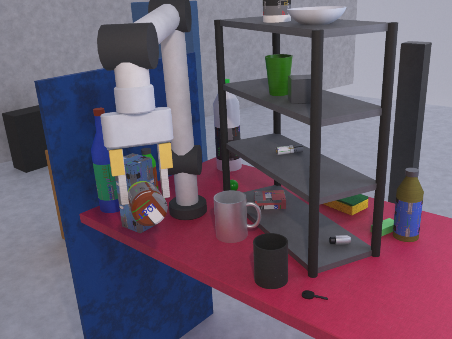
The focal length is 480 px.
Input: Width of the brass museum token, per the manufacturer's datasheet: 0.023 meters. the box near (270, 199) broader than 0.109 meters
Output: No.
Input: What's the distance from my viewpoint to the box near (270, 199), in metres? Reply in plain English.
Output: The depth of the box near (270, 199) is 1.319 meters.
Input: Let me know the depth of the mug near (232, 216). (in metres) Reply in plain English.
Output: Along the camera's viewing axis, the mug near (232, 216) is 1.166 meters out.
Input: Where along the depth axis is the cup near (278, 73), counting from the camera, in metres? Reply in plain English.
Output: Measured from the camera, the cup near (278, 73) is 1.105 meters away.
